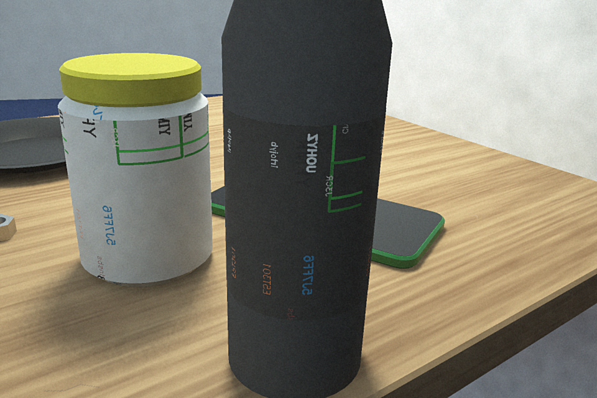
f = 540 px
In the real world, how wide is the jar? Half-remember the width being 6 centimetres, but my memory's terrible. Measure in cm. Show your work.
Depth: about 28.0 cm
Edges: (67, 172), (209, 167)
Size in pixels = sqrt((209 - 67)^2 + (172 - 167)^2) = 142 px
Actual size = depth * size in pixels / focal length = 28.0 * 142 / 540 = 7.4 cm
